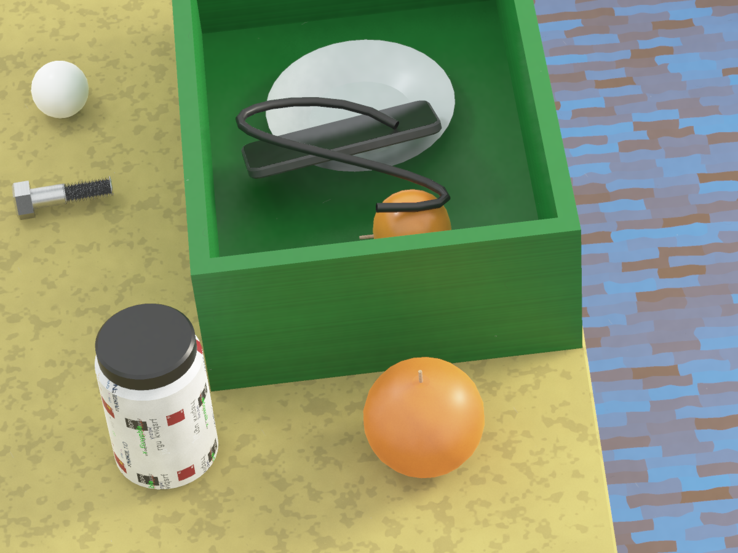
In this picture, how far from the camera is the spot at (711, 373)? 2.76m
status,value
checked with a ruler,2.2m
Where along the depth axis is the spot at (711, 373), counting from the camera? 2.2m
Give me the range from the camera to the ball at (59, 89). 1.58m
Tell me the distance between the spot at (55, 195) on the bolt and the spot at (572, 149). 0.92m
